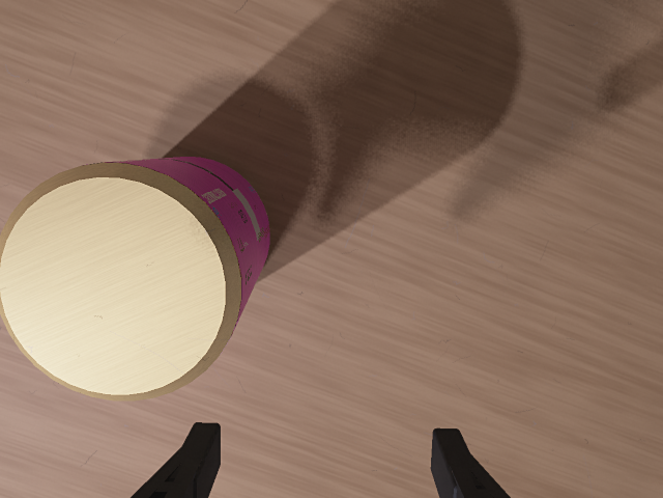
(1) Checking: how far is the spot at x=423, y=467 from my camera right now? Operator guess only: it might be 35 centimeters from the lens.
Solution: Its depth is about 29.6 centimeters.
